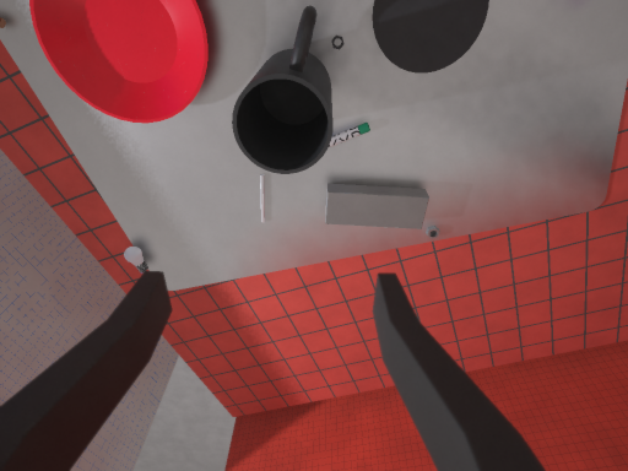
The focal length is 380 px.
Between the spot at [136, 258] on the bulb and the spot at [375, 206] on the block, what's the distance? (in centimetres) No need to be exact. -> 28
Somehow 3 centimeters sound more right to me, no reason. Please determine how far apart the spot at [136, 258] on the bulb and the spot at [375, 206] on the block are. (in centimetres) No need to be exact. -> 28
